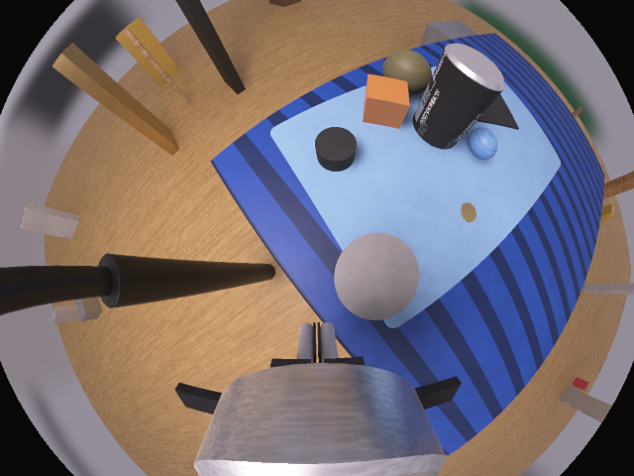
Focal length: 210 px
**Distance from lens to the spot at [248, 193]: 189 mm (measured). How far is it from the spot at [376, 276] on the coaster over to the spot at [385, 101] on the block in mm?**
152

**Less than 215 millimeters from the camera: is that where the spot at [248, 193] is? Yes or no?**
yes

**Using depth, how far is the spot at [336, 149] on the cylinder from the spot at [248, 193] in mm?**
90

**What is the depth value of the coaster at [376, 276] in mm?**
167

